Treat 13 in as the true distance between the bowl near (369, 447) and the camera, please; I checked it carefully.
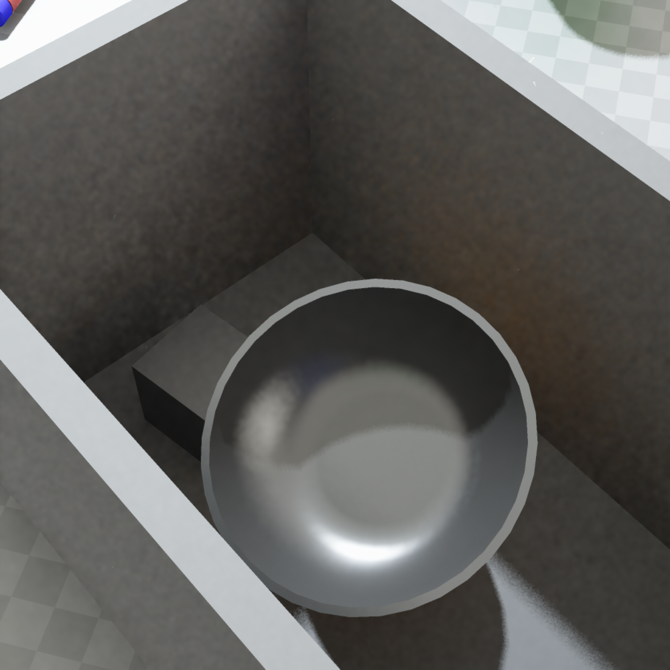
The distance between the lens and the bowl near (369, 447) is 13 in.
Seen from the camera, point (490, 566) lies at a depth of 14.8 in.
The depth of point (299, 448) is 13.2 in.
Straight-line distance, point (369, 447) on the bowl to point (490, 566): 2.9 in.
